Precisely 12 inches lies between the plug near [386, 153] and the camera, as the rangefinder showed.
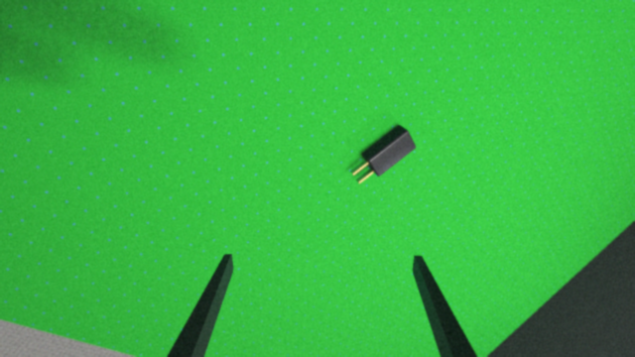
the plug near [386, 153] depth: 12 inches
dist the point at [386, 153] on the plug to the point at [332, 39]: 3.8 inches
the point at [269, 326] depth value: 14.6 inches
